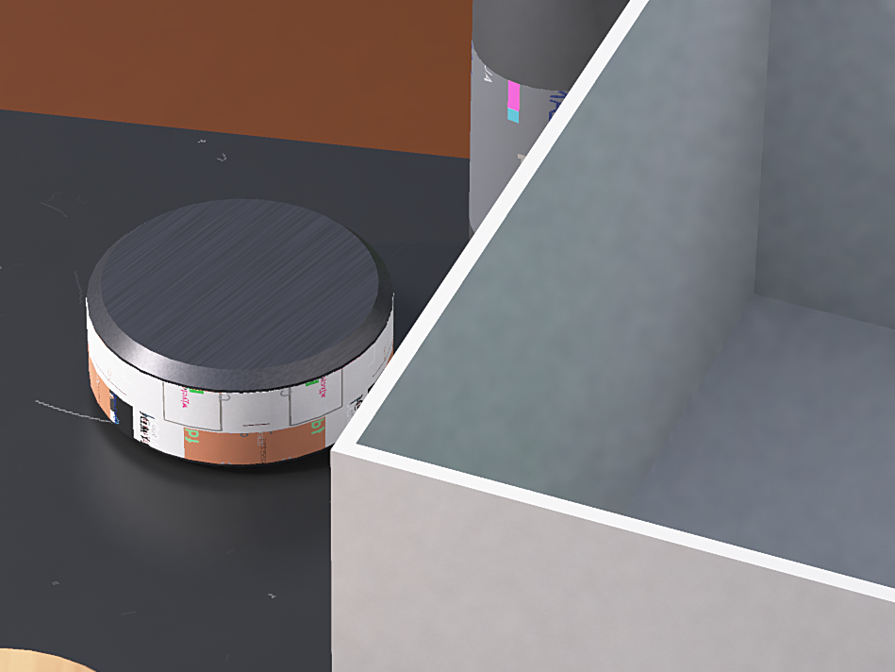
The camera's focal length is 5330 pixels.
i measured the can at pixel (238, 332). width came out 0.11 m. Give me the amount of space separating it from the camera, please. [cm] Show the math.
Actual span ≈ 11.0 cm (as stated)
Edges: (88, 334), (392, 334)
Span in the image = 392 - 88 = 304 px
Distance from the camera = focal length × actual span / span in the image = 5330 × 11.0 / 304 = 192.9 cm
